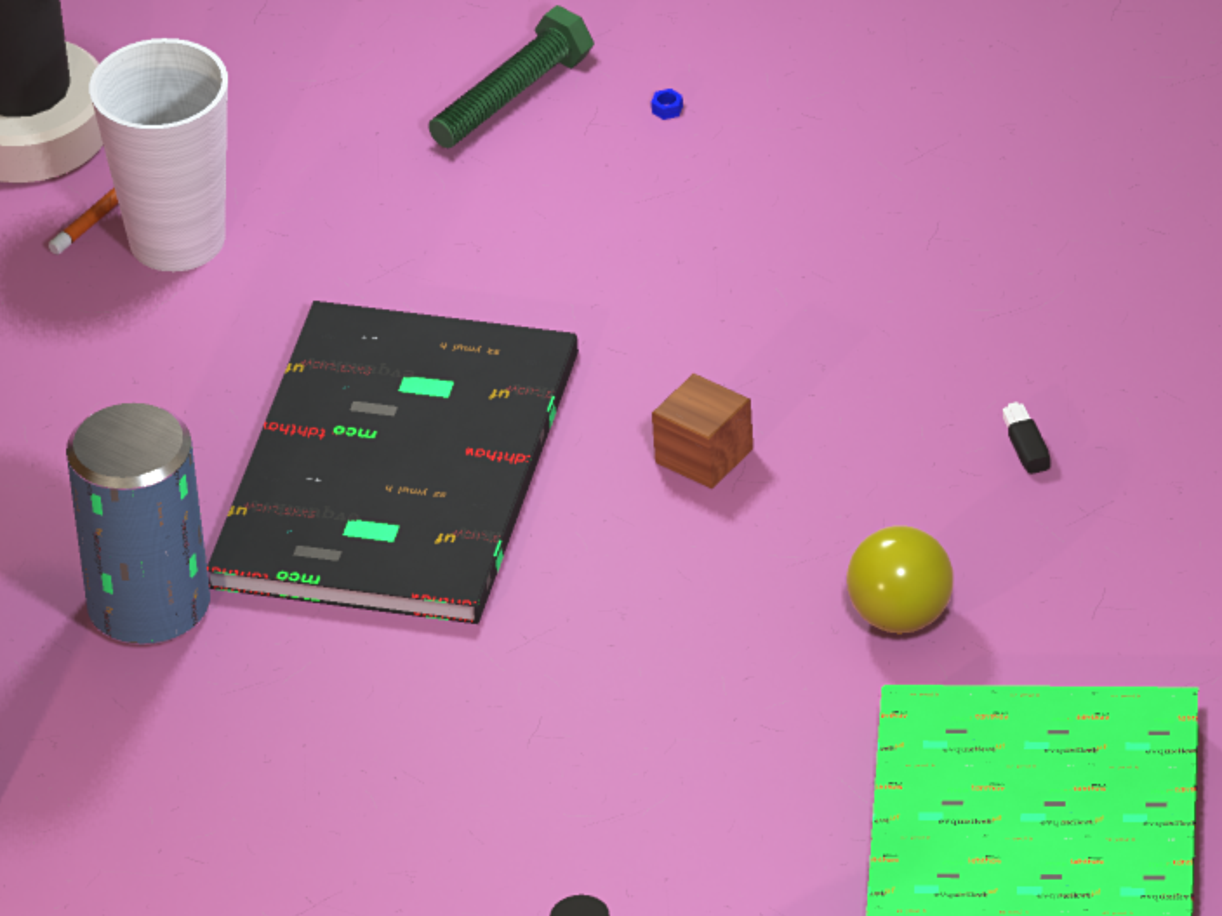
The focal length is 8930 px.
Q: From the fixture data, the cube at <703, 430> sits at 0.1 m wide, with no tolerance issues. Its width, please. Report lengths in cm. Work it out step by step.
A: Physical span ≈ 10.0 cm (given)
So the width is 10.0 cm.
